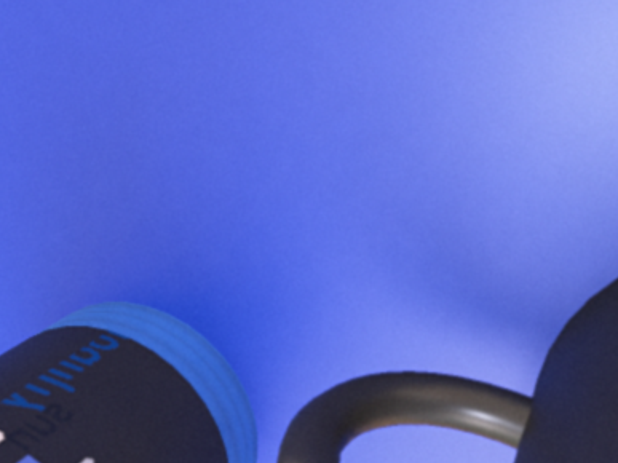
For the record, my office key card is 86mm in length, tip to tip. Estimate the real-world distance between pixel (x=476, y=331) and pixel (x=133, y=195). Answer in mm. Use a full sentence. A straight line from pixel (x=476, y=331) to pixel (x=133, y=195) would be 80mm long.
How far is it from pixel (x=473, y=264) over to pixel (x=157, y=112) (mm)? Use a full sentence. The 3D distance between pixel (x=473, y=264) and pixel (x=157, y=112) comes to 73mm.
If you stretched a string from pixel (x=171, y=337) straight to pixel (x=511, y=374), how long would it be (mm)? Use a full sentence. Taking depth into account, pixel (x=171, y=337) and pixel (x=511, y=374) are 74mm apart.
